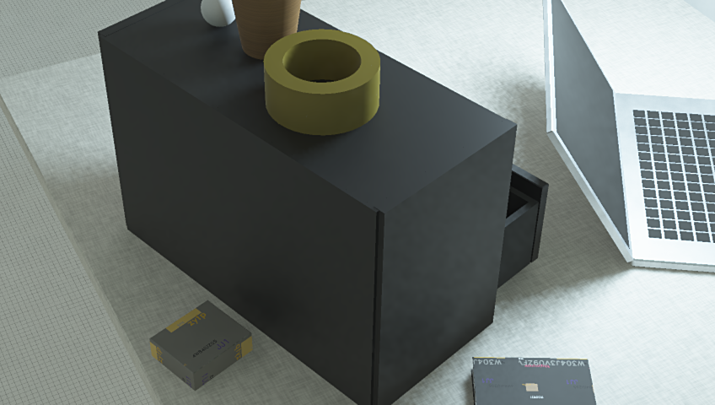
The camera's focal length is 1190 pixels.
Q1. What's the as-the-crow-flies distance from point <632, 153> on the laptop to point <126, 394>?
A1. about 38.6 inches

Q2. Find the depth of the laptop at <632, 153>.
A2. about 61.3 inches

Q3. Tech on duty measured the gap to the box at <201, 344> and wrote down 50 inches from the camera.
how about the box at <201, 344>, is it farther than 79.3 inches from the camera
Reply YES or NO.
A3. NO

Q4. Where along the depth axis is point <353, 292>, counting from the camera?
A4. about 45.2 inches

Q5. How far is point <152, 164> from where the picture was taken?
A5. about 52.1 inches

